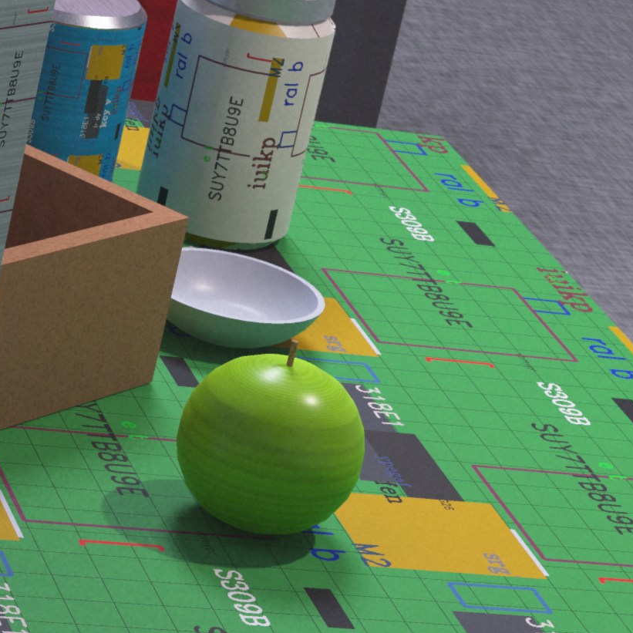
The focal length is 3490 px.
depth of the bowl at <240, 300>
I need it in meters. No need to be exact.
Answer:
1.6 m
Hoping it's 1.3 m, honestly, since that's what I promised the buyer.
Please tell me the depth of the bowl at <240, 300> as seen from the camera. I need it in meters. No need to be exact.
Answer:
1.6 m
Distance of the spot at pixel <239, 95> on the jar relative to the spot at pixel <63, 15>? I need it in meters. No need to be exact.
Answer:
0.1 m
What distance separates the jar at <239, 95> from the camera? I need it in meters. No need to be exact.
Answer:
1.6 m
